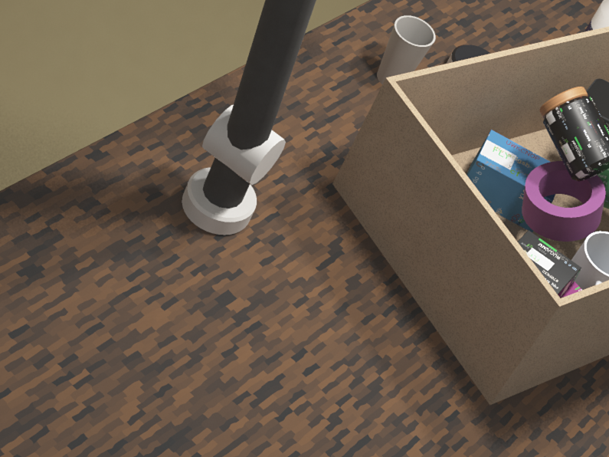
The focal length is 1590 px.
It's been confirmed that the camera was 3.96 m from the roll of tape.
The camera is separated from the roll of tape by 3.96 m.
